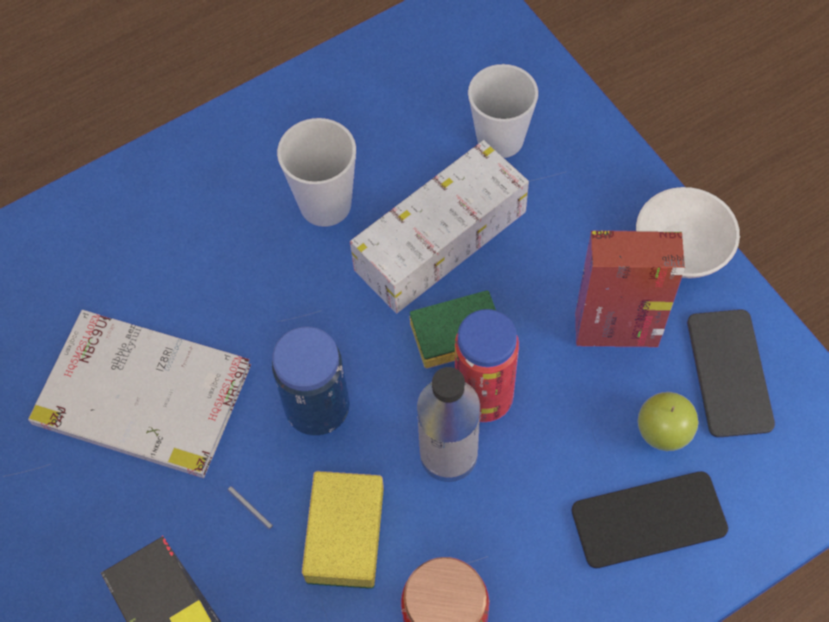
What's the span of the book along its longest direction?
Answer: About 20 cm.
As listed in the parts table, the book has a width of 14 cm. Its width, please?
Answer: 14 cm.
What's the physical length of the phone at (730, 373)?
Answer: About 14 cm.
